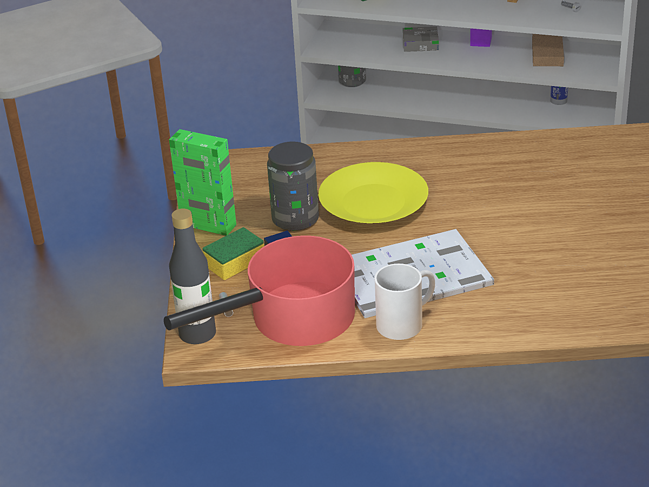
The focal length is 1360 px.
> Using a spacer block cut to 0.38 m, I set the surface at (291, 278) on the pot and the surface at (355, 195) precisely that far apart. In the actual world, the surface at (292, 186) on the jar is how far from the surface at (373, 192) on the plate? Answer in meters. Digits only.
0.27
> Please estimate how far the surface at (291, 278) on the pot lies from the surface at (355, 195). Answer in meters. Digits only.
0.38
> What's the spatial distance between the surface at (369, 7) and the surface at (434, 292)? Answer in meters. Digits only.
1.71
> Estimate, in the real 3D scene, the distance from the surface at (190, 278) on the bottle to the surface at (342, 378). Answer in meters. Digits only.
1.37
